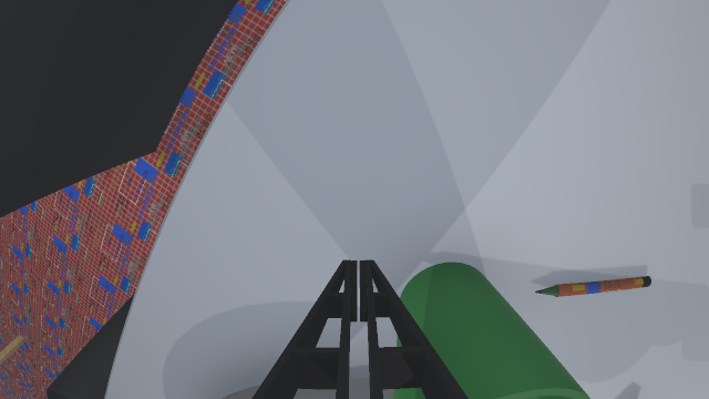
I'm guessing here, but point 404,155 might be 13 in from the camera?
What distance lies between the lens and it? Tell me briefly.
Measured from the camera, point 404,155 is 6.1 in away.

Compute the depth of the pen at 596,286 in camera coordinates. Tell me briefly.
Seen from the camera, the pen at 596,286 lies at a depth of 6.6 in.

